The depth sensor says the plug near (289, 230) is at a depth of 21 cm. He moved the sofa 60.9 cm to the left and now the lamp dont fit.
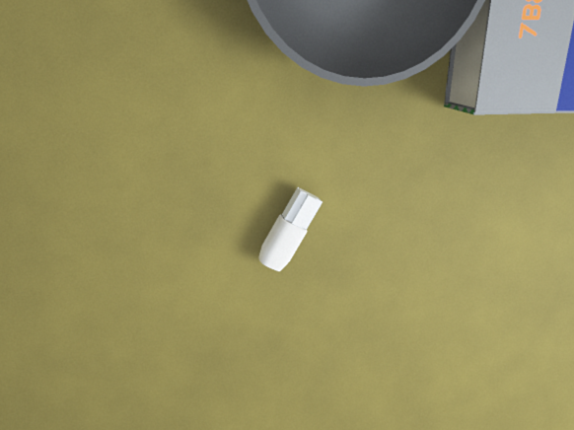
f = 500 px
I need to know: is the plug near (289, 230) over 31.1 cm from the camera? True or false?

false

